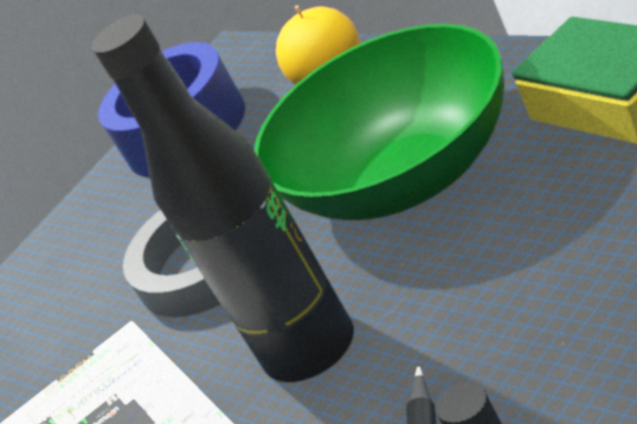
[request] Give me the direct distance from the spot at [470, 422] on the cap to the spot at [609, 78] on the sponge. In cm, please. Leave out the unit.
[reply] 24.8
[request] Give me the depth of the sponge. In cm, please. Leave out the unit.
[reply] 75.8
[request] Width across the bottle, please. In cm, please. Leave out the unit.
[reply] 5.8
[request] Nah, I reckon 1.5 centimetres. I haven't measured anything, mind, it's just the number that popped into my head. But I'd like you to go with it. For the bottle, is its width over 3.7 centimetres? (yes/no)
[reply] Yes
